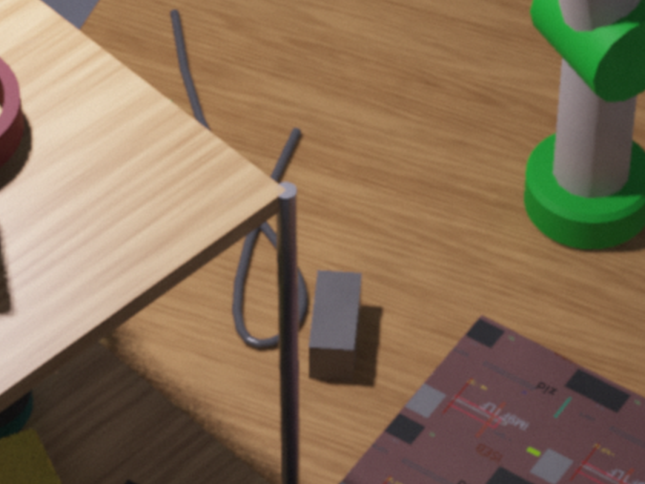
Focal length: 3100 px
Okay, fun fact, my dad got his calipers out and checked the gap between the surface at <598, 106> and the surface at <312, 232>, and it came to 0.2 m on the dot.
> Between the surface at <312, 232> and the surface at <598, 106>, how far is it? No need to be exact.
0.2 m.
